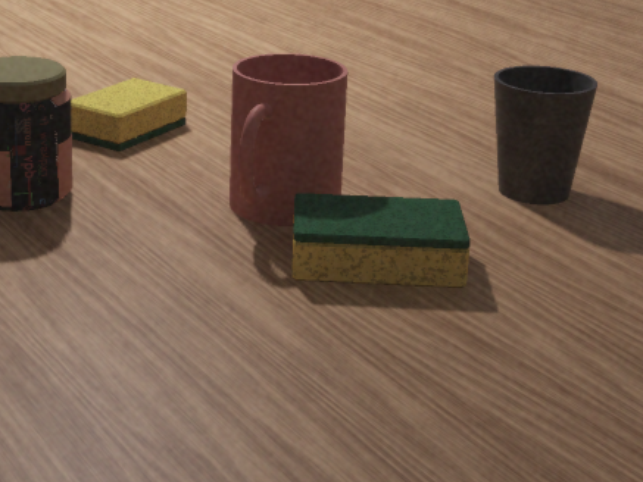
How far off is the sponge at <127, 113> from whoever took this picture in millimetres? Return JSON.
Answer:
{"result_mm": 1052}
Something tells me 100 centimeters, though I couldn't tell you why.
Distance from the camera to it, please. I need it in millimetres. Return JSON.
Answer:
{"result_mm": 1052}
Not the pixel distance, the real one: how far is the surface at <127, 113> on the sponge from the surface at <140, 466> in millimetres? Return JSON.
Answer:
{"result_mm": 458}
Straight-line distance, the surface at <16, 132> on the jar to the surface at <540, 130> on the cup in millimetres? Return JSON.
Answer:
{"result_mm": 368}
